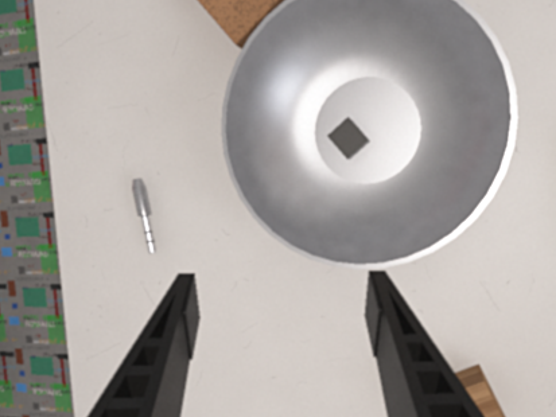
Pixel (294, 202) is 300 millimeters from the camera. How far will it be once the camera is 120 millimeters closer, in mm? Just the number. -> 180
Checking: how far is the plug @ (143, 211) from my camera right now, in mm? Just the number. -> 335
